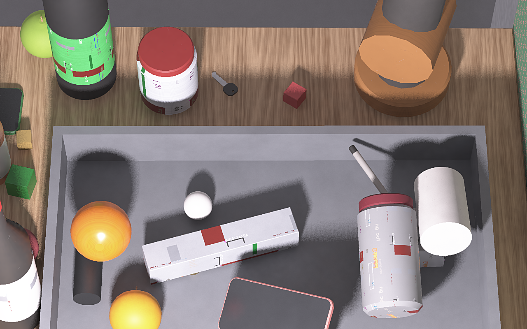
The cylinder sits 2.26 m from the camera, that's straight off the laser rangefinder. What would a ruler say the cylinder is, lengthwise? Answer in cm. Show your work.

Depth = 226.0 cm (given)
Endpoints: (86, 305), (89, 259)
Span in the image = √((89 - 86)² + (305 - 259)²) = 46 px
Focal length ≈ 1740 px
Real span = depth × span in the image / focal length = 226.0 × 46 / 1740 = 6.0 cm
